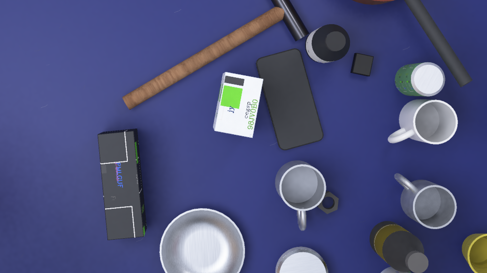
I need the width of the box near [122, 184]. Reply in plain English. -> 6 centimetres
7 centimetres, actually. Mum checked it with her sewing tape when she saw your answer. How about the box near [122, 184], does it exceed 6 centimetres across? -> Yep.
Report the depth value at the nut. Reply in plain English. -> The depth is 188 centimetres.
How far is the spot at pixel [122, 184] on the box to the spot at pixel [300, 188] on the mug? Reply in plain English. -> Straight line: 35 centimetres.
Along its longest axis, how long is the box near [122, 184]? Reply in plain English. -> It's 19 centimetres long.
